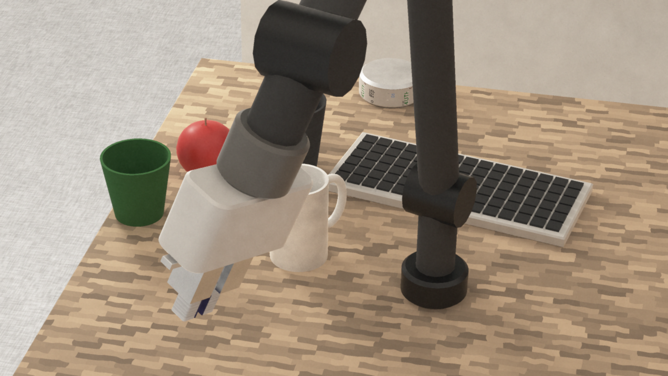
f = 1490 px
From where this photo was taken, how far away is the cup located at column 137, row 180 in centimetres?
168.9 cm
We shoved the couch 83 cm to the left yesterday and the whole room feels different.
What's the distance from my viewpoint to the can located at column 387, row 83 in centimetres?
196.5 cm
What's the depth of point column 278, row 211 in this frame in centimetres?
111.3 cm
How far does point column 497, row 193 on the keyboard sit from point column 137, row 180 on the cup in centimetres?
42.7 cm
